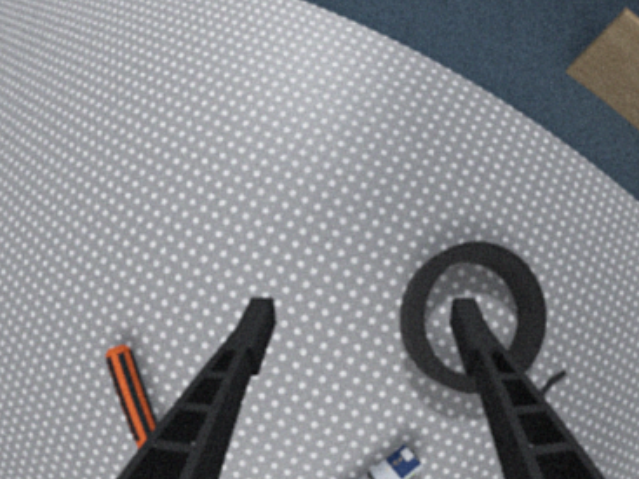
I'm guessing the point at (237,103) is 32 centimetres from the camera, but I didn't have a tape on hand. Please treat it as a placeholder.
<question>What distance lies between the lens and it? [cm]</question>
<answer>It's about 28.5 centimetres away.</answer>
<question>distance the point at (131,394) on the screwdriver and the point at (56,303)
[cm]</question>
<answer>Straight line: 9.7 centimetres.</answer>
